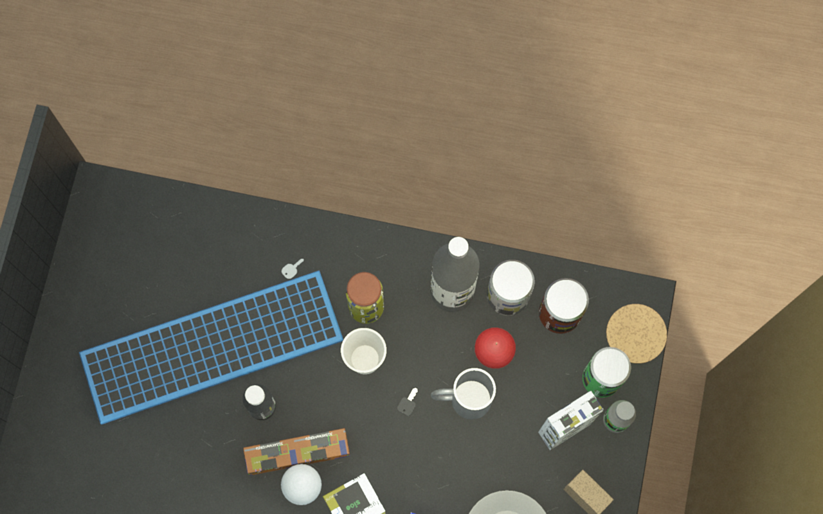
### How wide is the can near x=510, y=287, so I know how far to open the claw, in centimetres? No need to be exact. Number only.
7

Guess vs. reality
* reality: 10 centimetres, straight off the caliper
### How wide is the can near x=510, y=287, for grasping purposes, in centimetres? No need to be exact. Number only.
10

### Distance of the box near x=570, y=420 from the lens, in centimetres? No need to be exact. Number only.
320

